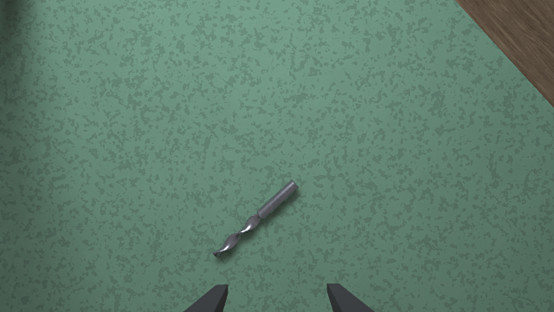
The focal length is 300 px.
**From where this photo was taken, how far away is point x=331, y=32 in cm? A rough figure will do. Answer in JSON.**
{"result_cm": 34}

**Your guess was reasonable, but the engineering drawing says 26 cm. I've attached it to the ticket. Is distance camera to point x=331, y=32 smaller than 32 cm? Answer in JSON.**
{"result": true}

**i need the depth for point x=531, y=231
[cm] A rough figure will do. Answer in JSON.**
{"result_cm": 26}

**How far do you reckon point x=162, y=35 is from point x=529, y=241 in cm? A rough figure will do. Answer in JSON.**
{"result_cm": 36}

